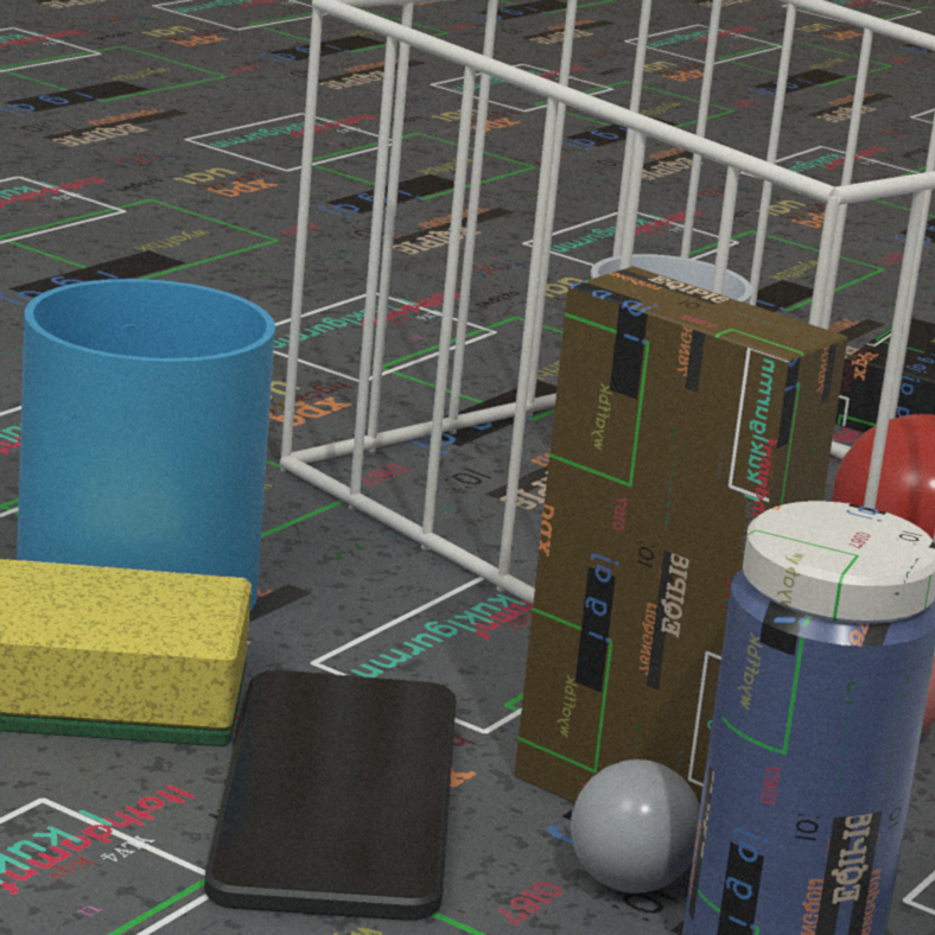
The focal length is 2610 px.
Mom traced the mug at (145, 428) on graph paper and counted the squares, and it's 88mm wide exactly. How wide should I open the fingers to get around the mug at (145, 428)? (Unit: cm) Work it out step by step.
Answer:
Actual size = 8.8 cm, as given
There's nothing to calculate: the width is 8.8 cm.
